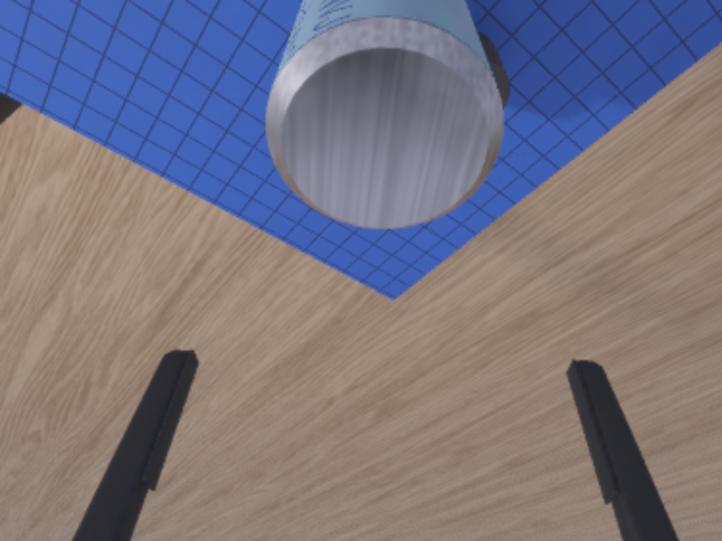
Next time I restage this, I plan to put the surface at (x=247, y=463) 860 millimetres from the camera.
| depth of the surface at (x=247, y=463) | 2402 millimetres |
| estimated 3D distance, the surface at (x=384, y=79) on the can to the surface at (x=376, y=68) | 3 millimetres |
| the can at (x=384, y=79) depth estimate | 94 millimetres |
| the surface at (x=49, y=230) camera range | 1332 millimetres |
